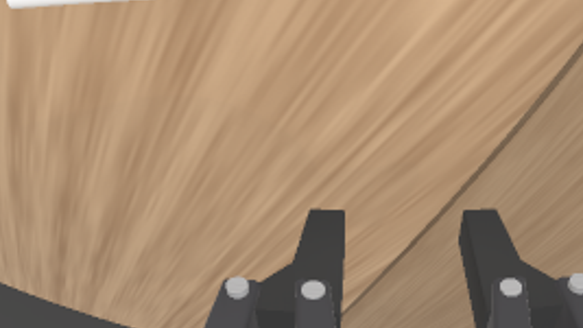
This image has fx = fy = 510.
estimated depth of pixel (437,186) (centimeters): 15
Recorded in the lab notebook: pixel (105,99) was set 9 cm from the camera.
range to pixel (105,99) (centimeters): 9
